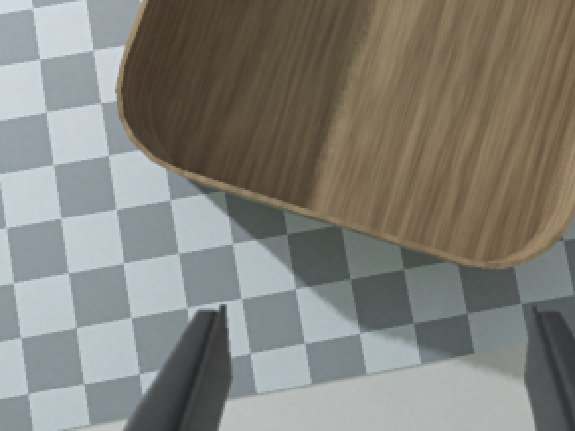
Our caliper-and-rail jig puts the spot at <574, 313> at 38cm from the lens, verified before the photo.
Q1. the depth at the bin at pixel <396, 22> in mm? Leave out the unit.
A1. 394

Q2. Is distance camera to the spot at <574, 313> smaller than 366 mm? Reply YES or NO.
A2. NO

